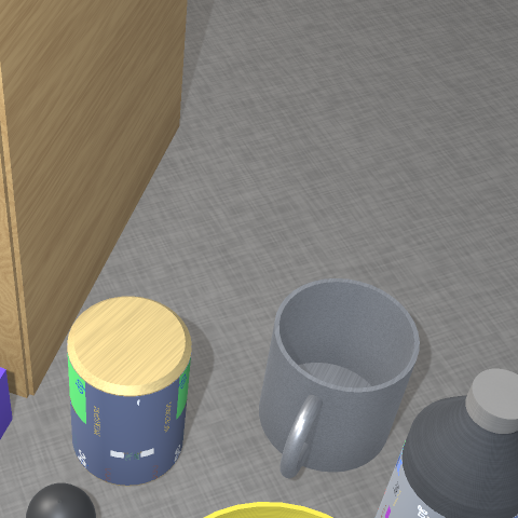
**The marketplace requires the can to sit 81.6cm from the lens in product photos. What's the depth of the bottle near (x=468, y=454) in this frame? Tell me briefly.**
Somewhere near 51.4cm.

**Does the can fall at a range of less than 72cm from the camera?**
yes

